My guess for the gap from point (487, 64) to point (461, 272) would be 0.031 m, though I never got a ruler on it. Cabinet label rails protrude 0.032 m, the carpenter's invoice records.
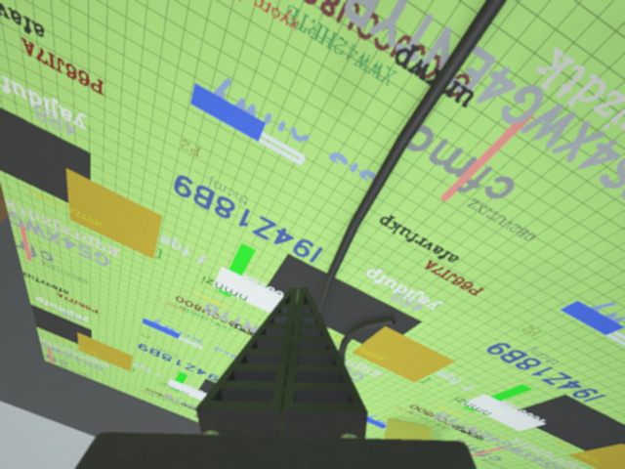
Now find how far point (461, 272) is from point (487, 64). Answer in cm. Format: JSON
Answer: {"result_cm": 12.2}
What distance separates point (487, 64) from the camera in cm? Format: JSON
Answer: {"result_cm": 13.5}
